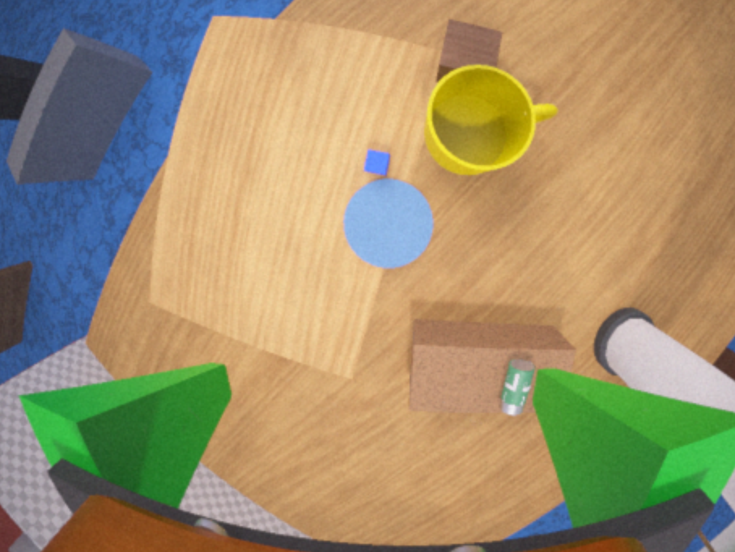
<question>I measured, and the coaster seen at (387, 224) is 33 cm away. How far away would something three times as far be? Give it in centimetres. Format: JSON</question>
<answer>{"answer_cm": 99}</answer>
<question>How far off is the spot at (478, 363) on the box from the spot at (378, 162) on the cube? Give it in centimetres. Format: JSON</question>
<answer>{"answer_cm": 19.9}</answer>
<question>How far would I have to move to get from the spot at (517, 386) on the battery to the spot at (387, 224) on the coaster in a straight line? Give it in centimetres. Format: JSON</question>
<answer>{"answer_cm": 18.9}</answer>
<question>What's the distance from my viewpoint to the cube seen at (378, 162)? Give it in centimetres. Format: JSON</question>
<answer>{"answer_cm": 30.2}</answer>
